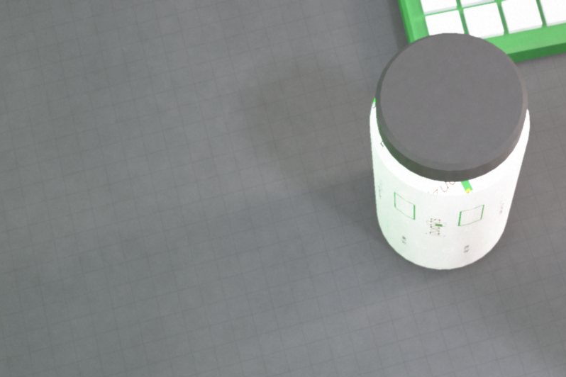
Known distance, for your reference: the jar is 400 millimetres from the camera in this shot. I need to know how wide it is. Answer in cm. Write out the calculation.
Depth: about 40.0 cm (given)
Endpoints: (372, 150), (523, 150)
Size in pixels = 523 - 372 = 151 px
Focal length: about 1050 px
True size = depth * size in pixels / focal length = 40.0 * 151 / 1050 = 5.8 cm
